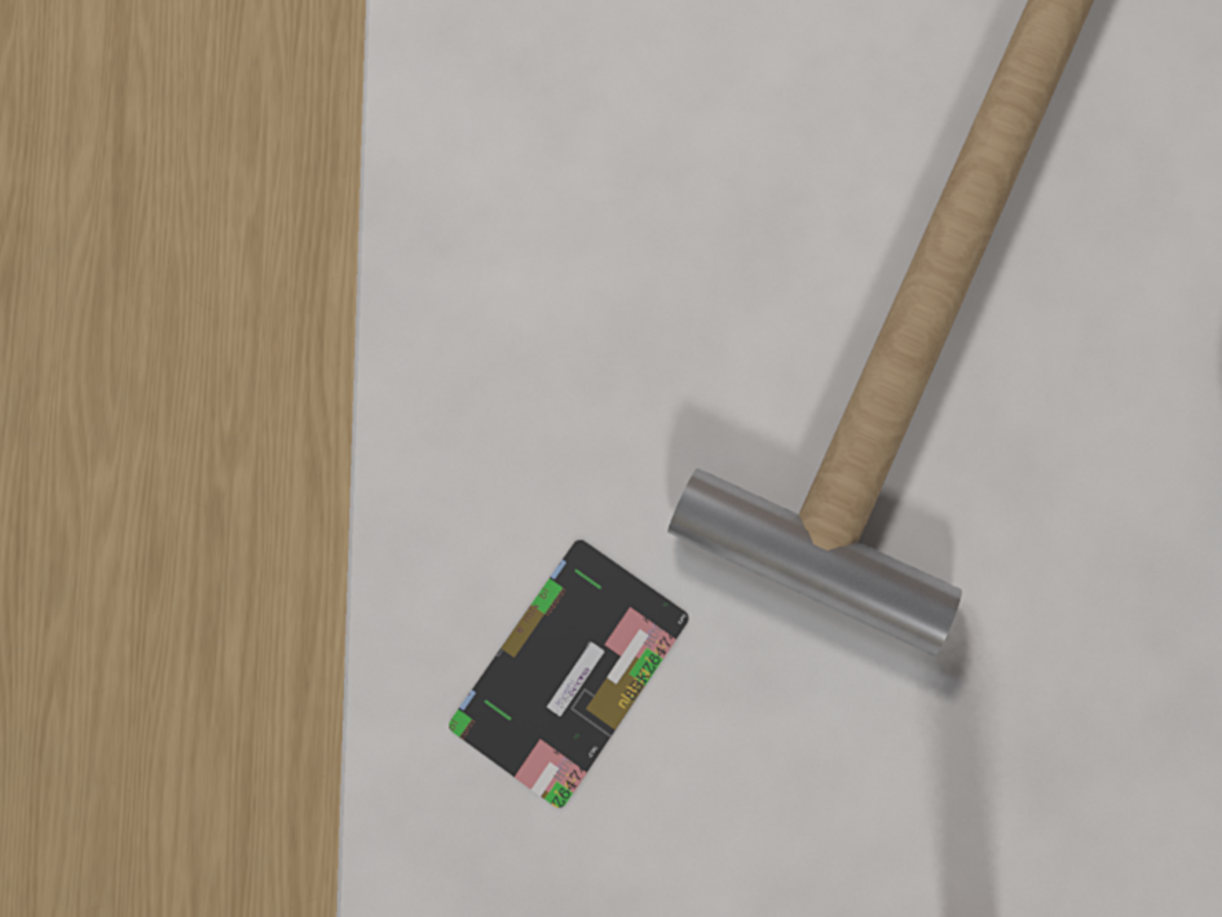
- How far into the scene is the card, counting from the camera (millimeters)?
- The card sits about 530 mm away.
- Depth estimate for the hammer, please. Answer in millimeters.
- 532 mm or so.
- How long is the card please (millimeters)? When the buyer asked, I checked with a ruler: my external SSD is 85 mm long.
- I'd say 86 mm.
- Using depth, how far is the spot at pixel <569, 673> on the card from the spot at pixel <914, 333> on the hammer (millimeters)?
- Around 185 mm.
